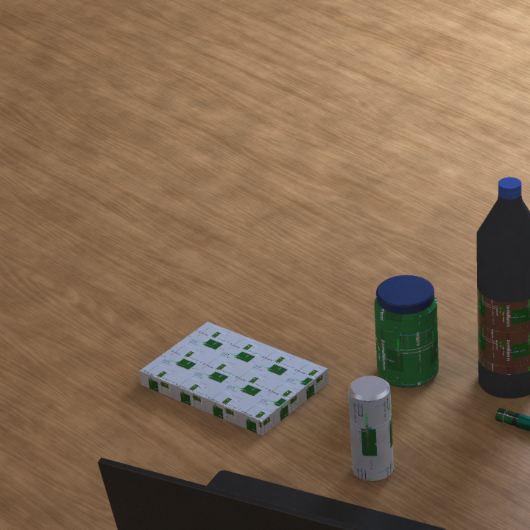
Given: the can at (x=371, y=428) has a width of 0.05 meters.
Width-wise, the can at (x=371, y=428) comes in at 0.05 meters.
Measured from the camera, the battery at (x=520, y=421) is 2.54 meters away.
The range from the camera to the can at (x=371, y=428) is 2.41 meters.
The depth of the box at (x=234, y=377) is 2.61 meters.
